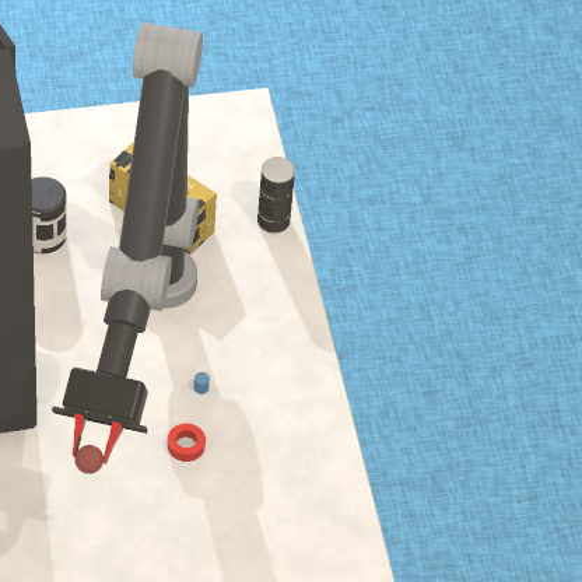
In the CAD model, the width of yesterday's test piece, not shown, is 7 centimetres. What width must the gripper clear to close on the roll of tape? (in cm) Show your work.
Distance ≈ 393.7 cm
Opposite edges: (168, 442), (204, 442)
Size in the image = 204 − 168 = 36 px
Focal length ≈ 2630 px
True size = distance × size in the image / focal length = 393.7 × 36 / 2630 = 5.4 cm
